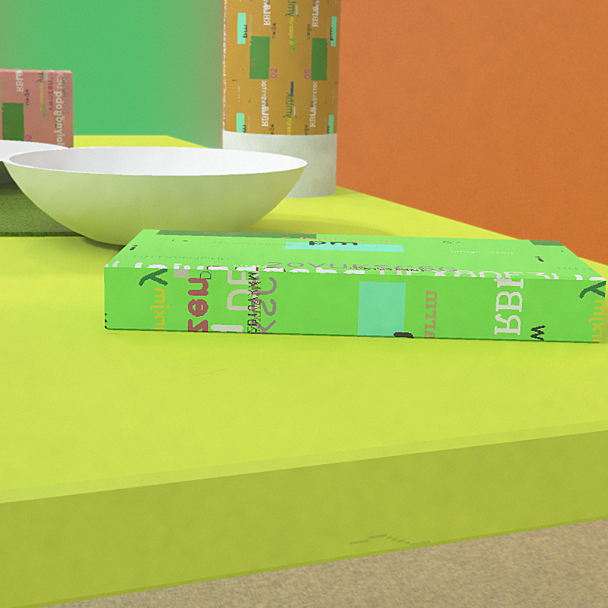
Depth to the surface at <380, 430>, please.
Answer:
The camera is 11in from the surface at <380, 430>.
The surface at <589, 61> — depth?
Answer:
Close to 150.6in.
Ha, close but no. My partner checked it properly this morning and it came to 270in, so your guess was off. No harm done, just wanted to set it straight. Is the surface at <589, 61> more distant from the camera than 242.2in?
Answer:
Yes
